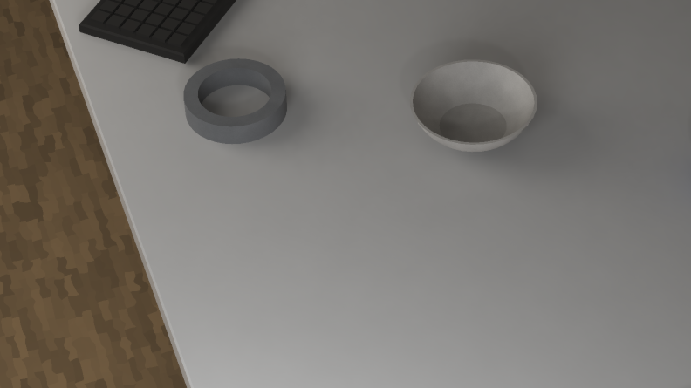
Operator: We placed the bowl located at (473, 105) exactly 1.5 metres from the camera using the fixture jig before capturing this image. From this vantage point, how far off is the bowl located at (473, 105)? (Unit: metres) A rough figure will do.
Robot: 1.5 metres
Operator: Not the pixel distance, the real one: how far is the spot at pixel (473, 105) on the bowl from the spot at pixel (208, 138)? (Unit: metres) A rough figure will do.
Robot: about 0.2 metres
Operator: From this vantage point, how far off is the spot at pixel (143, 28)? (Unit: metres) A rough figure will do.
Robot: about 1.6 metres
